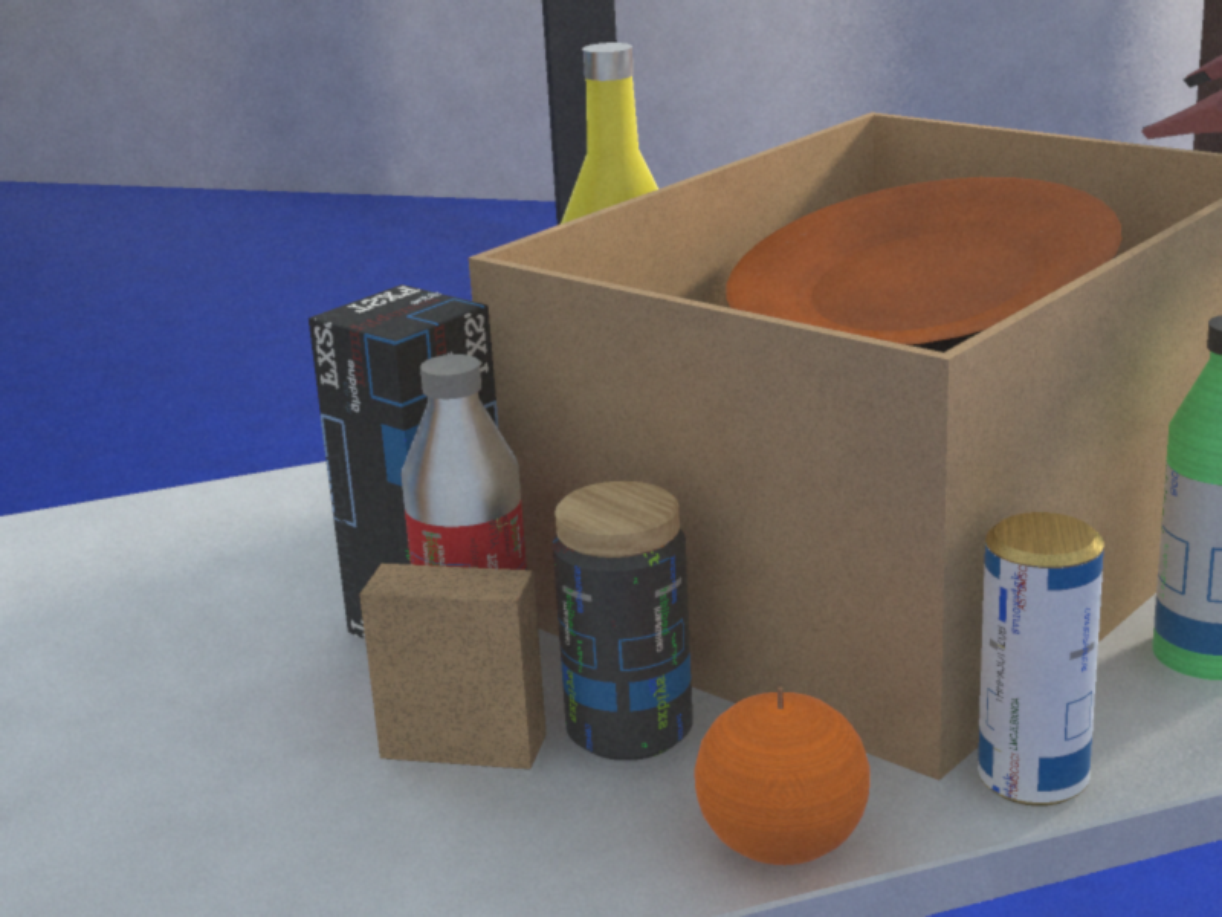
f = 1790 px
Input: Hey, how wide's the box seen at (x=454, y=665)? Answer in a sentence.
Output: My estimate is 86 mm.
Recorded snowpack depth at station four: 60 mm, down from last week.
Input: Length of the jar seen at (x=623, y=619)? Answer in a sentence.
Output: My estimate is 141 mm.
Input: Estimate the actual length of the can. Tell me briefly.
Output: About 139 mm, I think.
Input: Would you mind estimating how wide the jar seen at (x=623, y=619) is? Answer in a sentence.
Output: I'd say 65 mm.
